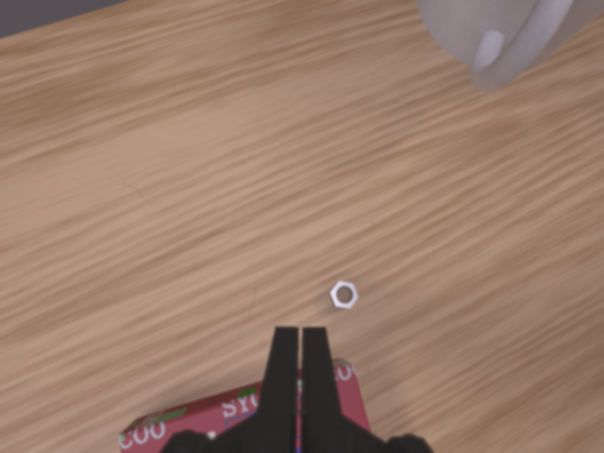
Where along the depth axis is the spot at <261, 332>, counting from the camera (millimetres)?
Around 157 millimeters.
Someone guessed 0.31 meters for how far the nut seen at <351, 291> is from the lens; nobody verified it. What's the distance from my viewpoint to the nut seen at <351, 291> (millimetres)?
Around 160 millimeters.
